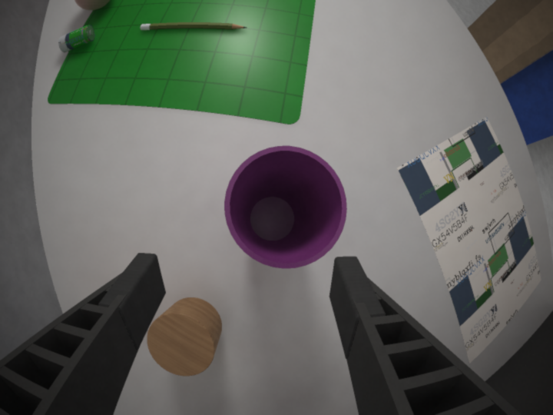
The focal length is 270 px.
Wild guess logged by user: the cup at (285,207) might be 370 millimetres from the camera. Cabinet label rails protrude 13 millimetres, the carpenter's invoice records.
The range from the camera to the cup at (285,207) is 258 millimetres.
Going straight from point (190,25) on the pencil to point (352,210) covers 294 millimetres.
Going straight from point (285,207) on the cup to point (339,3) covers 308 millimetres.
